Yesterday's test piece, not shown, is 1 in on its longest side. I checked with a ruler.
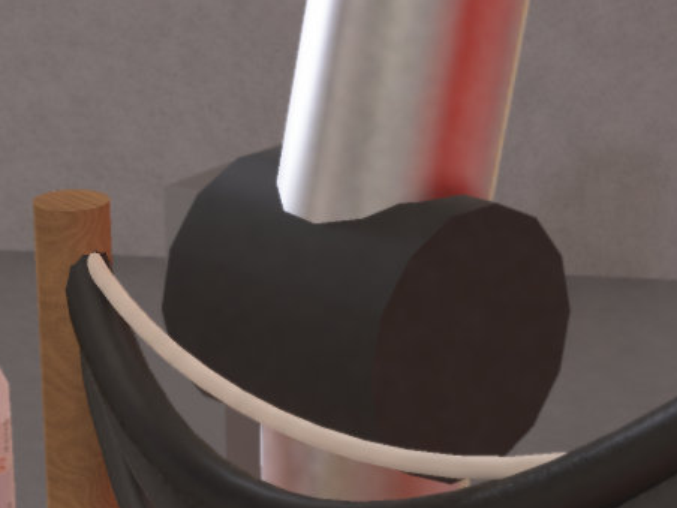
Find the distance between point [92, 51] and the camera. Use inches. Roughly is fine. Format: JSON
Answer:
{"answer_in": 177}
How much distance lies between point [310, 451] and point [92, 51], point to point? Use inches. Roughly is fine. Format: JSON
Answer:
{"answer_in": 145}
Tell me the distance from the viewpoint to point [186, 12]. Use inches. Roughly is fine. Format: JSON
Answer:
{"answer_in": 175}
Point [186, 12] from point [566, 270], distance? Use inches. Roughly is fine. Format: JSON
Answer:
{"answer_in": 31}
